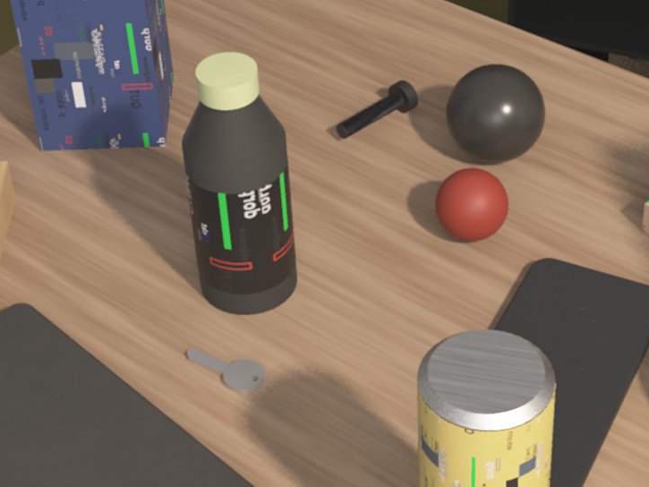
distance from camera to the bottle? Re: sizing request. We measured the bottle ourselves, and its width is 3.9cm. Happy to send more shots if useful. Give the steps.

Physical size ~ 3.9 cm, as given
Edge pixels: (187, 190), (288, 177)
Apparent size = sqrt((288 - 187)**2 + (190 - 177)**2) = 102 px
Focal length ~ 1590 px
Depth = focal length * physical size / apparent size = 1590 * 3.9 / 102 = 60.8 cm
